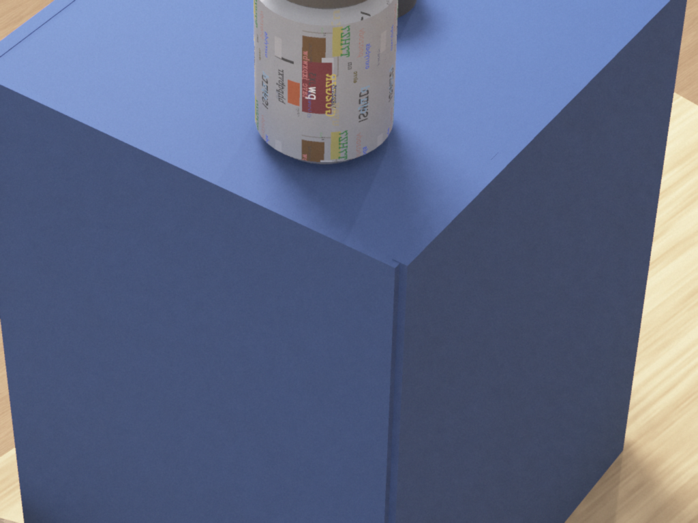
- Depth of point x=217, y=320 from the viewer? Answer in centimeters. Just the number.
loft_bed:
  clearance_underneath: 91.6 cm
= 103.4
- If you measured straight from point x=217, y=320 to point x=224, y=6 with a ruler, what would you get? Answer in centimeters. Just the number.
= 15
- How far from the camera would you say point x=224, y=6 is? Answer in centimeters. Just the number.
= 107.4
